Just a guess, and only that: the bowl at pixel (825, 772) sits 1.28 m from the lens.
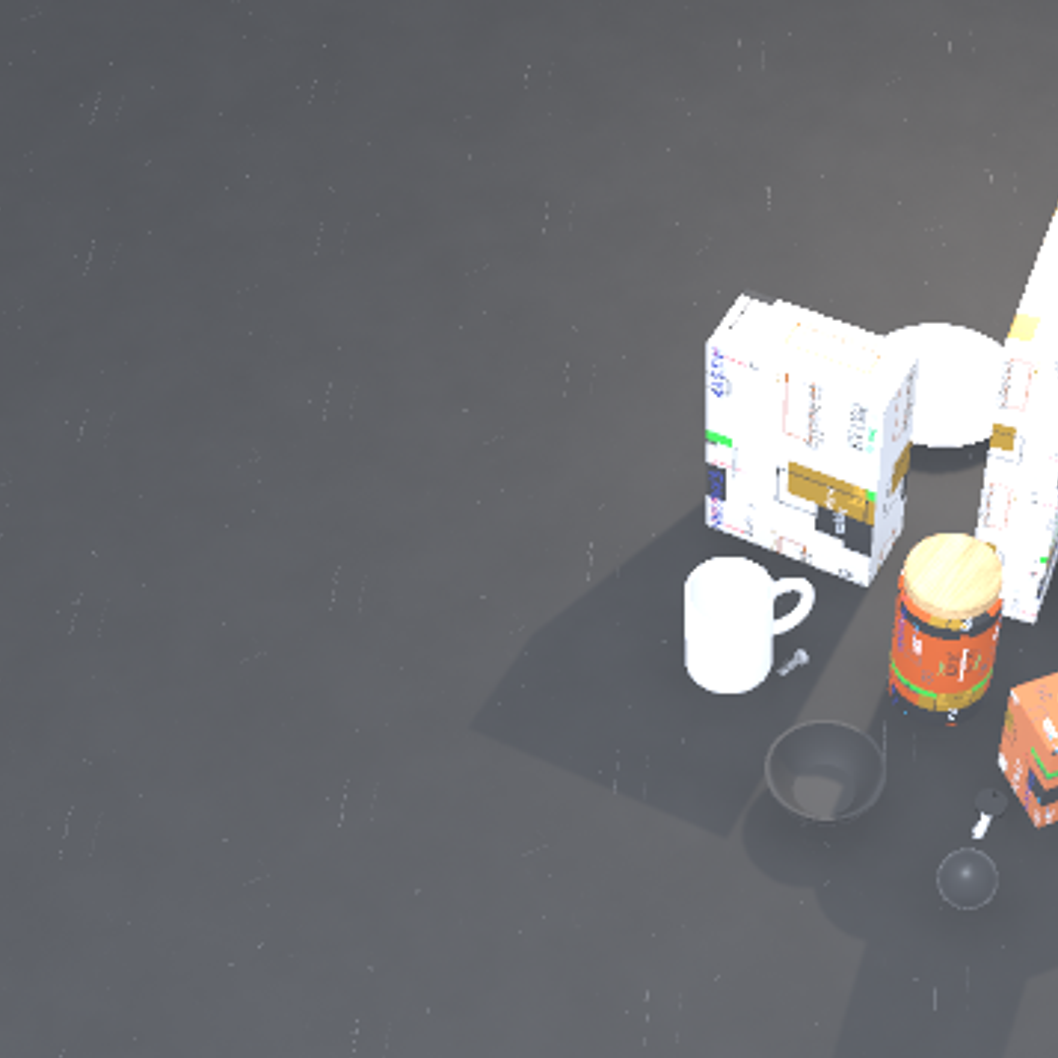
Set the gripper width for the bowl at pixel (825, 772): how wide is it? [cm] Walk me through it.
Depth ~ 169.8 cm
Opposite edges: (766, 772), (884, 772)
Size in the image = 884 - 766 = 118 px
Focal length ~ 2300 px
Real size = depth * size in the image / focal length = 169.8 * 118 / 2300 = 8.7 cm
